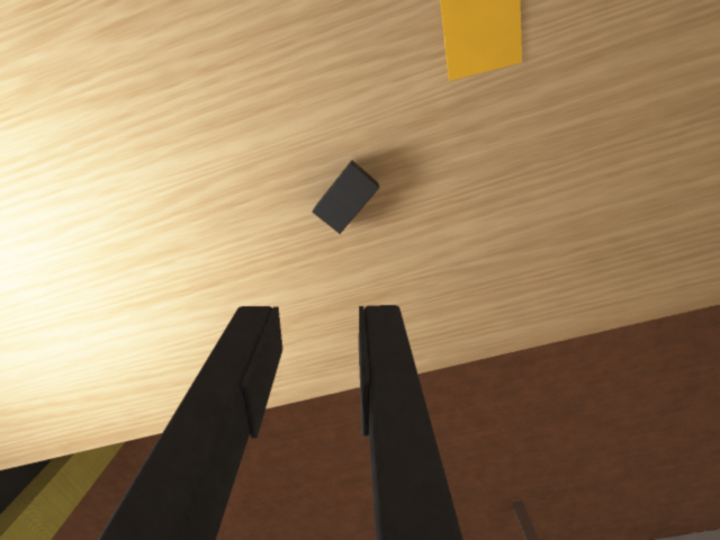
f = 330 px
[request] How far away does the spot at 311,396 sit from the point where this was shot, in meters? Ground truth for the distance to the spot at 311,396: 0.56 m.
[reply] 0.56 m
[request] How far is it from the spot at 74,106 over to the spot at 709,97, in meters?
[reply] 0.733 m
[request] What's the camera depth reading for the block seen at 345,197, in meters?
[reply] 0.39 m
